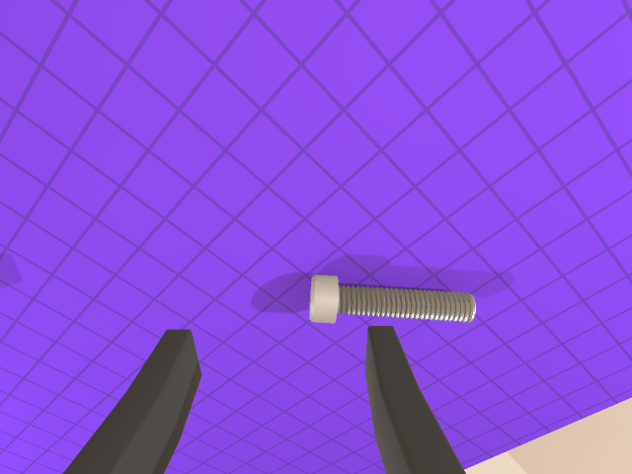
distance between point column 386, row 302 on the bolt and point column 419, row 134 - 4.1 in
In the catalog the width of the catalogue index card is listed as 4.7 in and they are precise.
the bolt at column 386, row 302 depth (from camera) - 9.3 in
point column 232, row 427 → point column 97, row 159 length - 10.4 in
